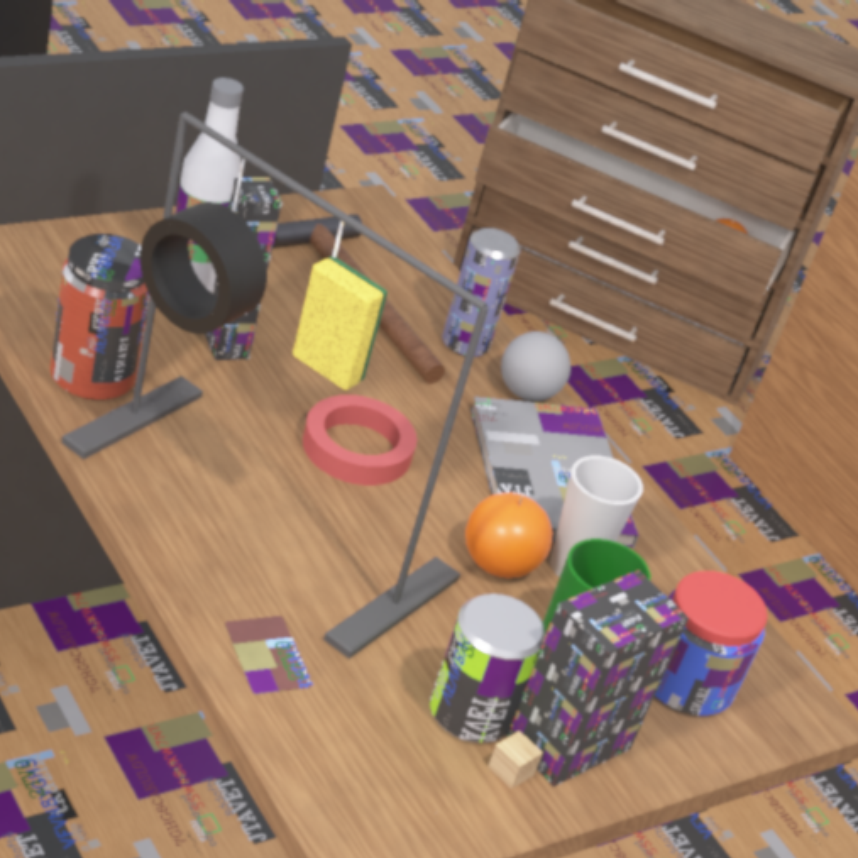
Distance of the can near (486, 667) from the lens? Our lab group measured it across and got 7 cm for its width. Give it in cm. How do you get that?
True span = 7.0 cm (given)
Opposite edges: (445, 652), (526, 683)
Span in the image = √((526 - 445)² + (683 - 652)²) = 87 px
Focal length ≈ 1900 px
Depth = focal length × true span / span in the image = 1900 × 7.0 / 87 = 152.9 cm
